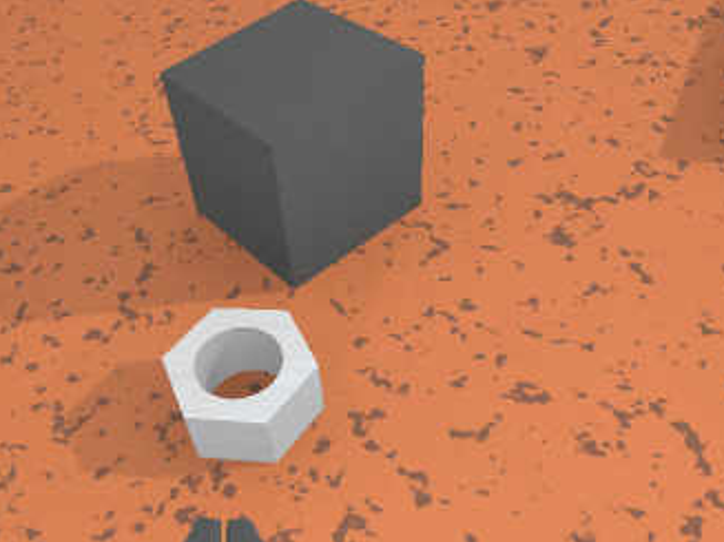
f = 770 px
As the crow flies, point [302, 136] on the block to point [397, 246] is 5 centimetres.
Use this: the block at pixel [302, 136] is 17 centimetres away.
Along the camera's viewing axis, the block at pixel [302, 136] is 17 centimetres out.
